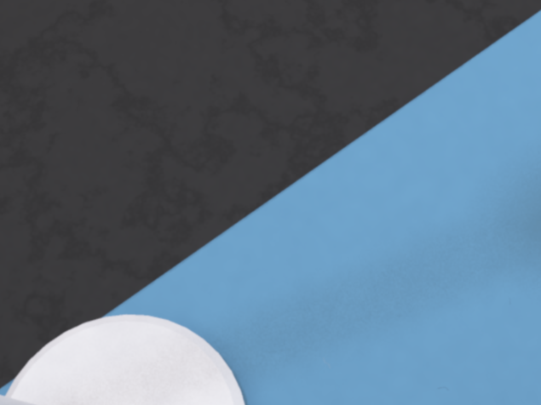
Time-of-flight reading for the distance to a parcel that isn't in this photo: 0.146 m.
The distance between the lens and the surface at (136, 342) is 0.412 m.
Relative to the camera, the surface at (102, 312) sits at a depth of 1.316 m.
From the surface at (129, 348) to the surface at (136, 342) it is 0.004 m.
